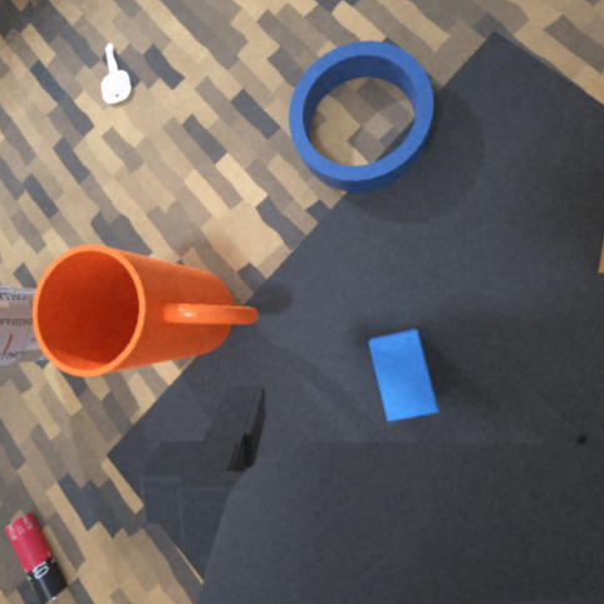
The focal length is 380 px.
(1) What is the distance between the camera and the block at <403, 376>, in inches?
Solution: 8.7 in
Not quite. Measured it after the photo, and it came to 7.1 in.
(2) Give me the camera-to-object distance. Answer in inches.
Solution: 7.1 in
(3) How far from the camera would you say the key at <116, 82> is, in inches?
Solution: 10.2 in
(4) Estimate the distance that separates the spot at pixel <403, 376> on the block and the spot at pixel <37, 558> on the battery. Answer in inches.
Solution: 10.2 in
